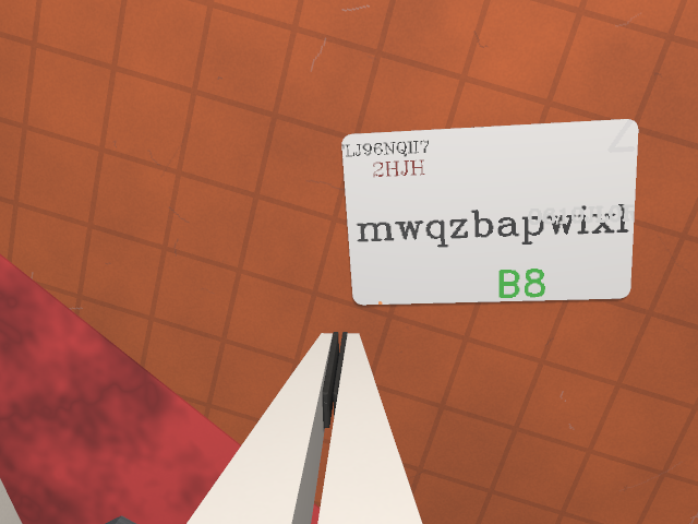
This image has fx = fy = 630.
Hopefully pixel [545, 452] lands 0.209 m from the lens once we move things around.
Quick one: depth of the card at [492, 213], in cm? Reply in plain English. About 18.8 cm from the camera.
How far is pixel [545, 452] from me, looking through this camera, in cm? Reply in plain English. 20.7 cm or so.
